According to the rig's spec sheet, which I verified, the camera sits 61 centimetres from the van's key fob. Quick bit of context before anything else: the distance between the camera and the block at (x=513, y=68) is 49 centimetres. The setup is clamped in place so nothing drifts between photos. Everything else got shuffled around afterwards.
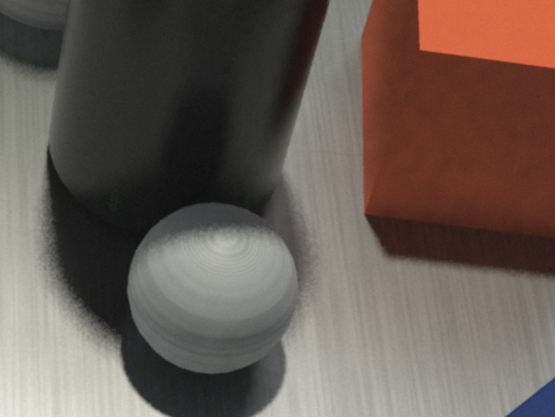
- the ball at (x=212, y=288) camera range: 46.5 centimetres
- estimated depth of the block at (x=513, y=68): 49 centimetres
